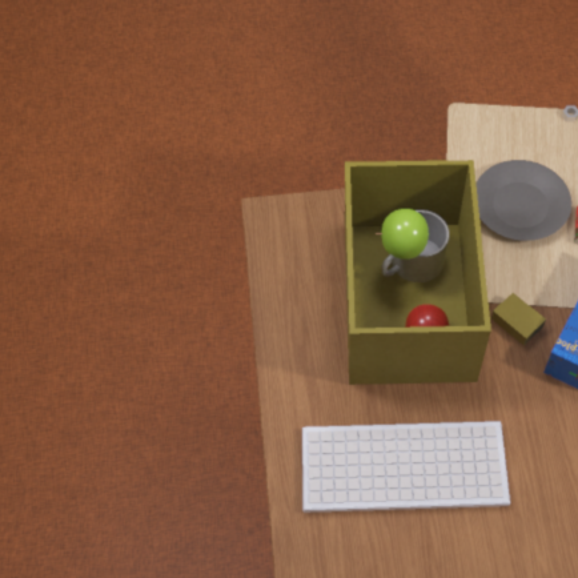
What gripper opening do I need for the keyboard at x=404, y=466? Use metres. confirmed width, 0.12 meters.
0.12 m
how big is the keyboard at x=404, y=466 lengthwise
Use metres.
0.29 m
